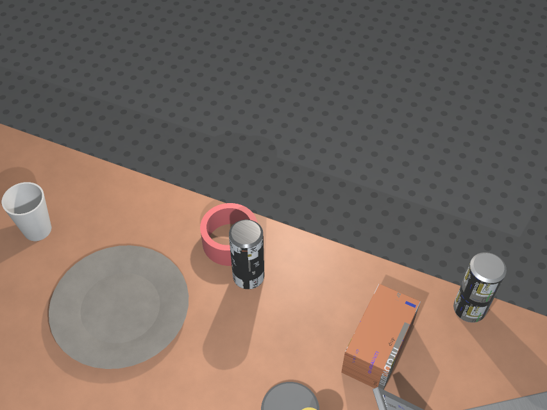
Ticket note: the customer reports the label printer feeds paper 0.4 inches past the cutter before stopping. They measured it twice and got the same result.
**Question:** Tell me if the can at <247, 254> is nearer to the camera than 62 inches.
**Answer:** Yes

